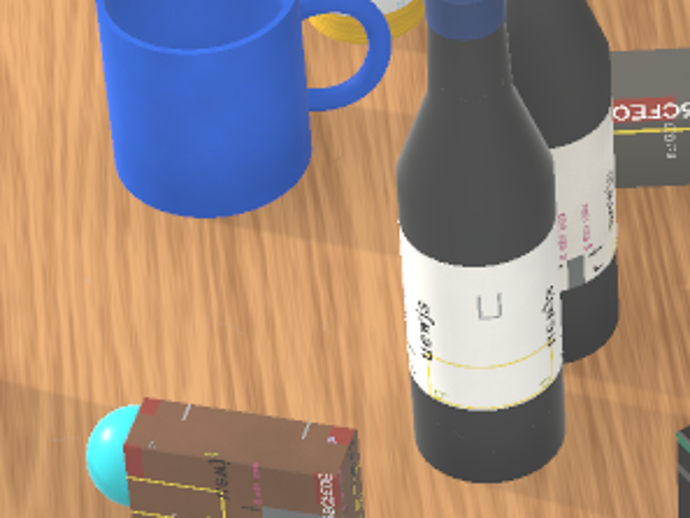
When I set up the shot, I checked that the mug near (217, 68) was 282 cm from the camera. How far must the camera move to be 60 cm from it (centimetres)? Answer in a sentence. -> That would be 222 cm.
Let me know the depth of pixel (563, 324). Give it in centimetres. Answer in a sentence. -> Measured from the camera, pixel (563, 324) is 277 cm away.
